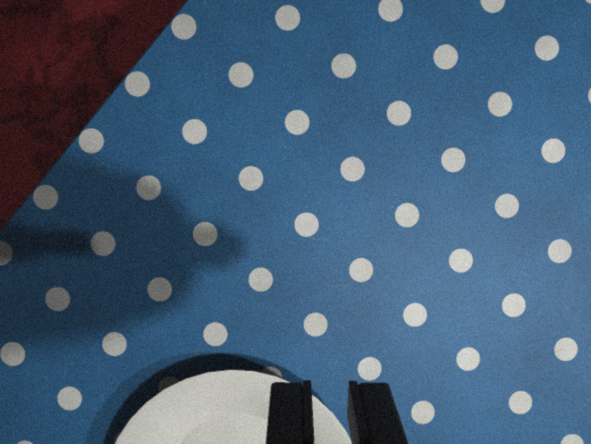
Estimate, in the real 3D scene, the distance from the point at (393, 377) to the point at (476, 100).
179 mm
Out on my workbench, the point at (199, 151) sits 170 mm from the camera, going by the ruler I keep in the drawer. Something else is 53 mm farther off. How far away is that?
223 mm
